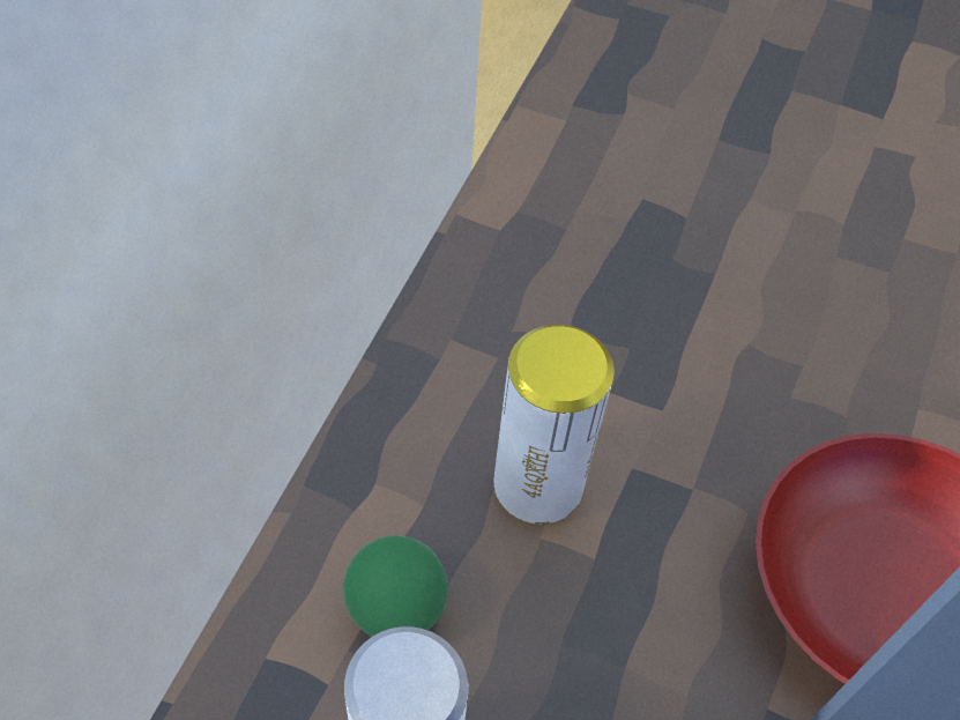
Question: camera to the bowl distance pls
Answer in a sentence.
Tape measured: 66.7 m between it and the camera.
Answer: I think there's been a mix-up: it looks like 66.7 cm, not 66.7 m.

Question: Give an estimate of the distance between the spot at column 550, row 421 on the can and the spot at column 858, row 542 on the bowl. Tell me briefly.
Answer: Looks like 22.2 cm.

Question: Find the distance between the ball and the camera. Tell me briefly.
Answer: 59.9 cm.

